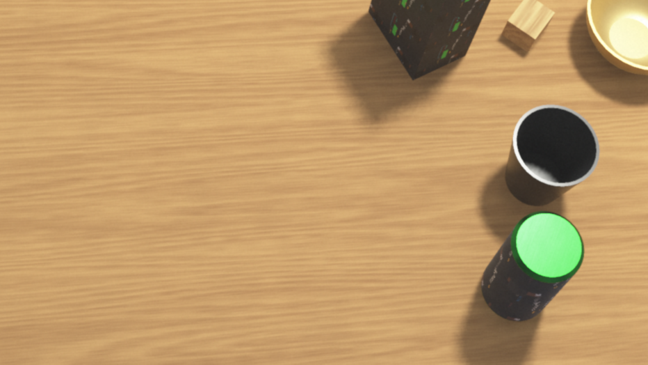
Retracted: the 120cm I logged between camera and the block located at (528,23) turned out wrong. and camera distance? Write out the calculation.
Physical size ≈ 3.6 cm
Edges: (513, 13), (542, 33)
Apparent size = √((542 - 513)² + (33 - 13)²) = 35 px
Focal length ≈ 1280 px
Depth = focal length · physical size / apparent size = 1280 · 3.6 / 35 = 131.7 cm
